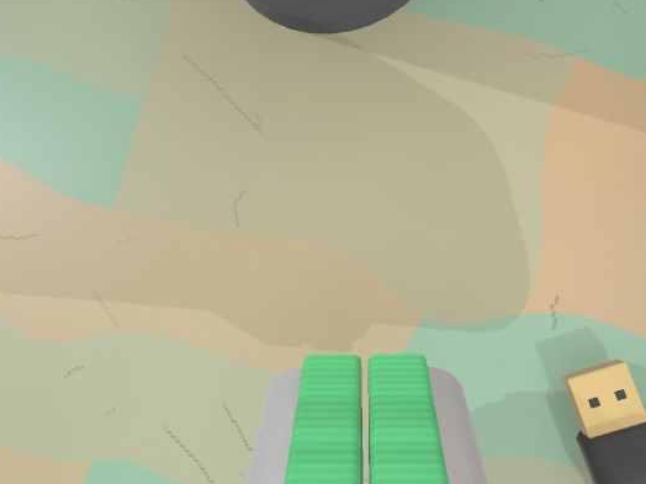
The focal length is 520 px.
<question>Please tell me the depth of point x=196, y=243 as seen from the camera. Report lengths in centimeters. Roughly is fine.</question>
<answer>Somewhere near 13cm.</answer>
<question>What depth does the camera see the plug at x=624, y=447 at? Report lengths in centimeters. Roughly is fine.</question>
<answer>Maybe 10cm.</answer>
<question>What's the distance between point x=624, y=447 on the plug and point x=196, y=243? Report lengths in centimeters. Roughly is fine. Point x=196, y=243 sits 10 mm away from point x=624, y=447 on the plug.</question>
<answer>10 mm can't be right. It looks like about 10cm.</answer>
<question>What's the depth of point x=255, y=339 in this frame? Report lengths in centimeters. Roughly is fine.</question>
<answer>Roughly 12cm from the viewpoint.</answer>
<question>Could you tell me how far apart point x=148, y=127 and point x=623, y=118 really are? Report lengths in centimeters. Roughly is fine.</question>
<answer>It comes to 11cm.</answer>
